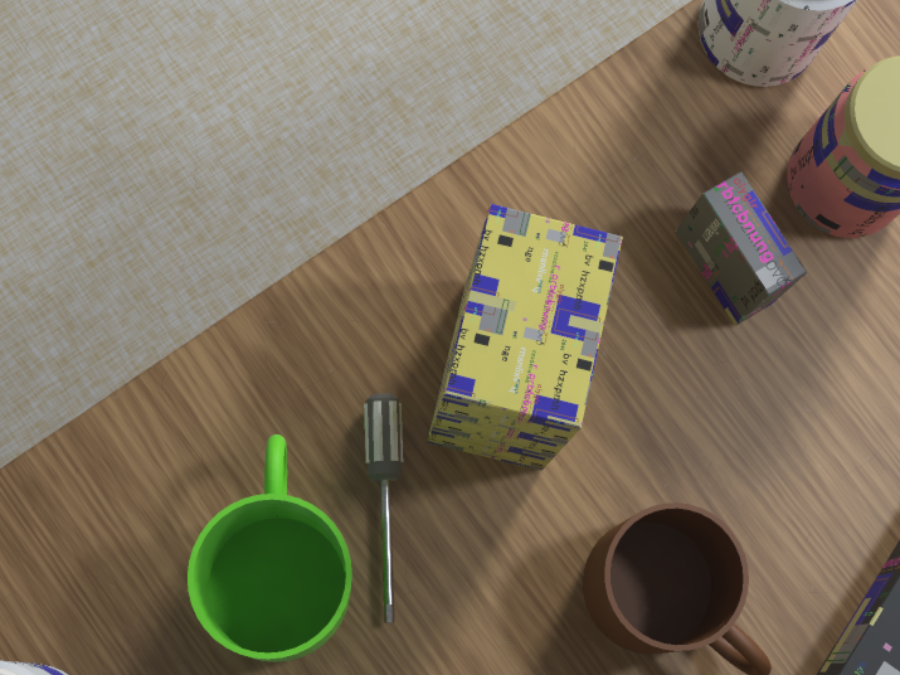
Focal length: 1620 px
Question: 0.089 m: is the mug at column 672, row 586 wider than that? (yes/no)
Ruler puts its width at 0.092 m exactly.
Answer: Yes.

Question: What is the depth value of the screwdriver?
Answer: Roughly 0.968 m.

